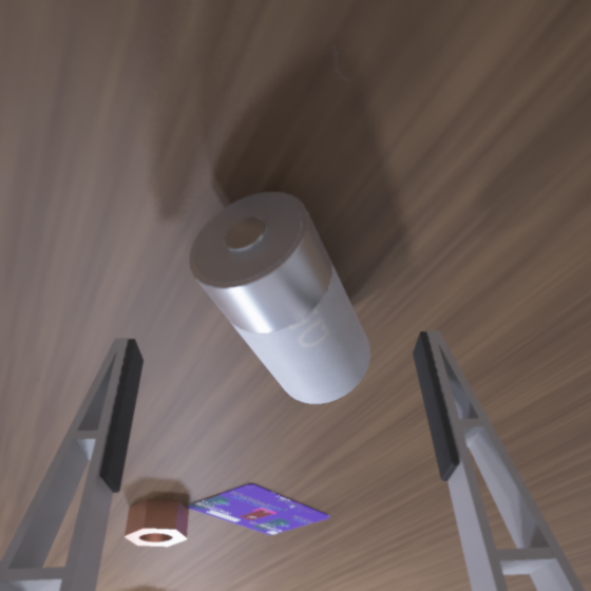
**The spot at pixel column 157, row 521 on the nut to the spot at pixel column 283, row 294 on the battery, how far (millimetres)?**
233

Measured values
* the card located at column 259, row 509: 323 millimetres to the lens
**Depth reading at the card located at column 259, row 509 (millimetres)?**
323

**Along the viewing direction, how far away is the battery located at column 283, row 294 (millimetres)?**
120

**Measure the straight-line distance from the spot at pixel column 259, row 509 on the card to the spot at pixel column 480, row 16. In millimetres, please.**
300

